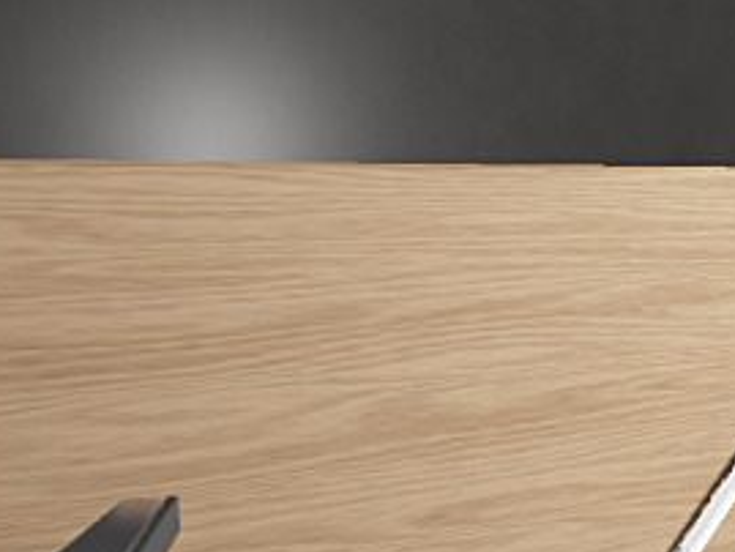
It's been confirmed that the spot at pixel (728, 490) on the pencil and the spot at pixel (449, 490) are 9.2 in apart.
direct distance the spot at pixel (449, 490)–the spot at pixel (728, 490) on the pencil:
9.2 in
